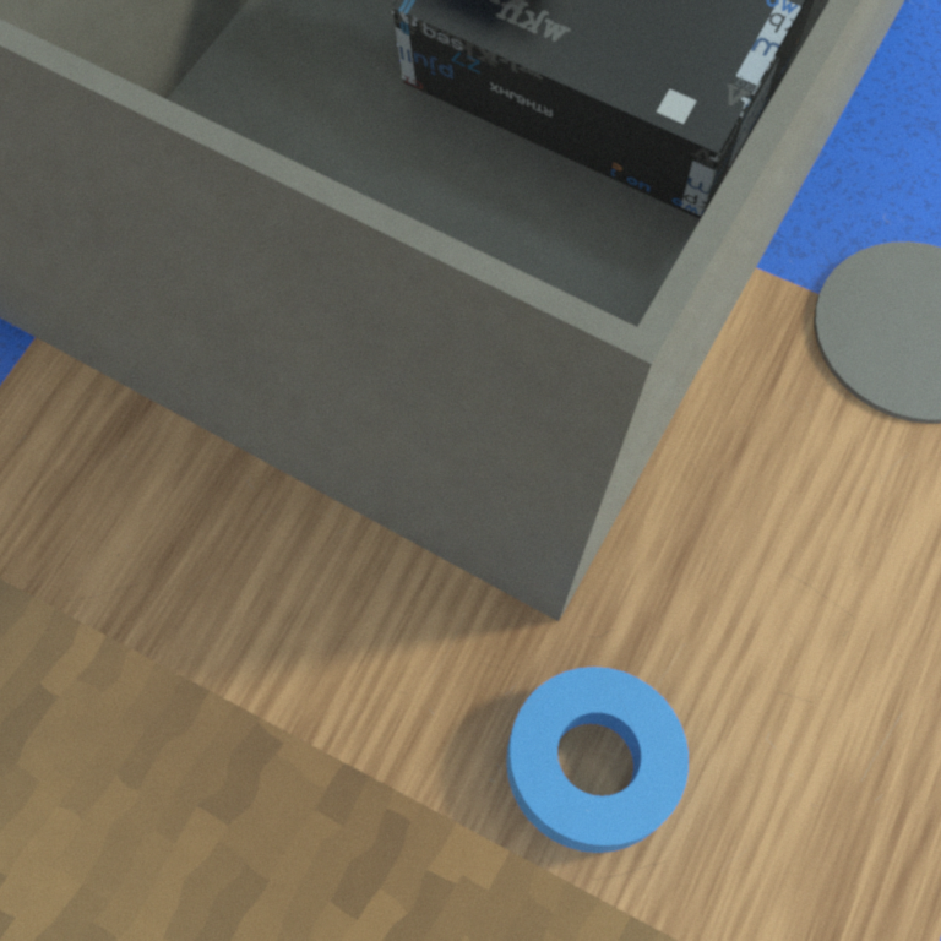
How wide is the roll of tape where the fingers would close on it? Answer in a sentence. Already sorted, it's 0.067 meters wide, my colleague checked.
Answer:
The span of the roll of tape from edge to edge is 0.067 meters.
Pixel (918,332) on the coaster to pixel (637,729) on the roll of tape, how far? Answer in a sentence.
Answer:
Measured point to point, pixel (918,332) on the coaster and pixel (637,729) on the roll of tape are 0.233 meters apart.
